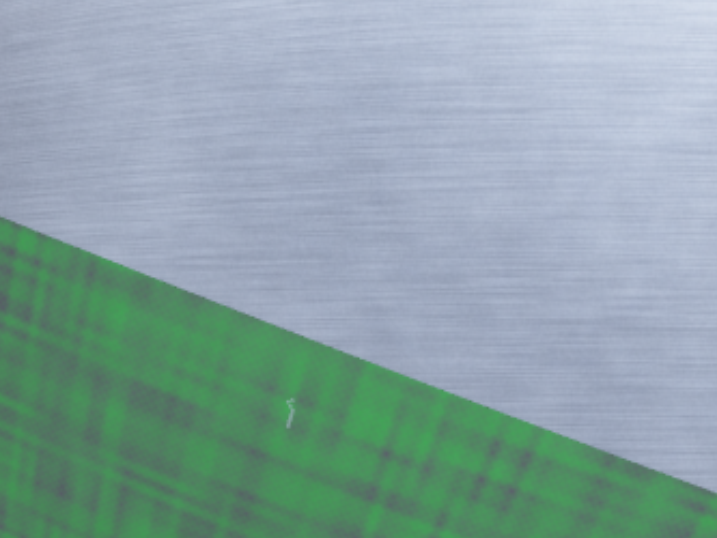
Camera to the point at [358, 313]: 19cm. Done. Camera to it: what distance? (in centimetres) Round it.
19cm

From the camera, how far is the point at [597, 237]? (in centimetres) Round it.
18cm

